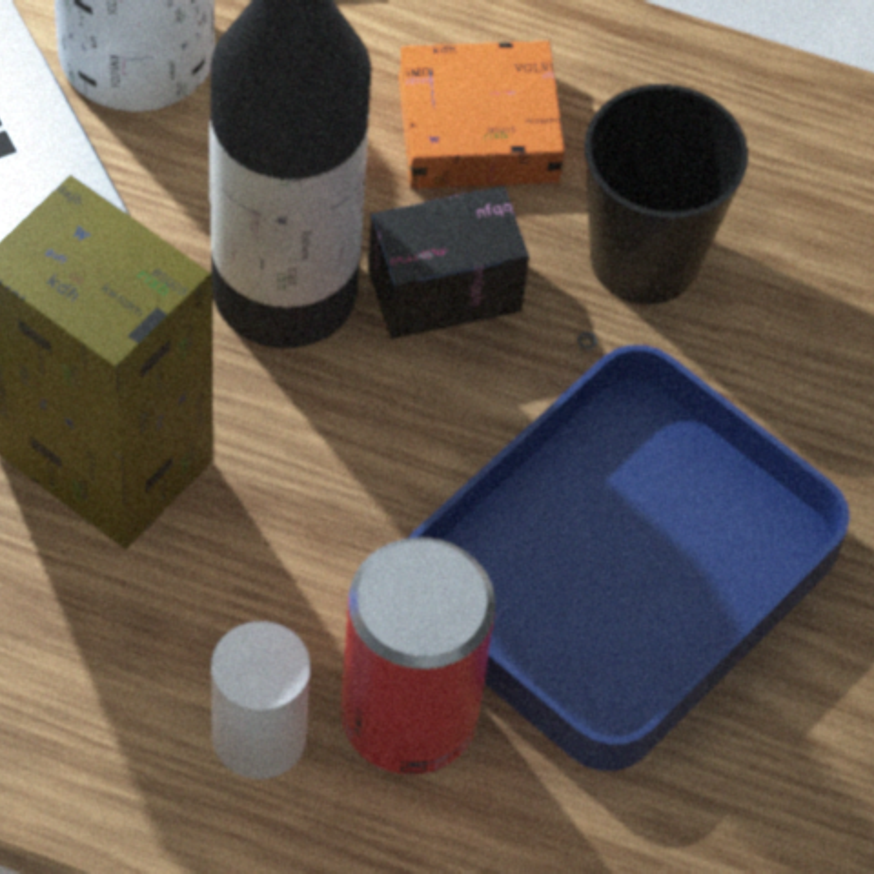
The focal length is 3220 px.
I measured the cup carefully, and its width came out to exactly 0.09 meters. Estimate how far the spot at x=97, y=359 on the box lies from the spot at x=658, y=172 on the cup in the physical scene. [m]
0.45 meters
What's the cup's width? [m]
0.09 meters
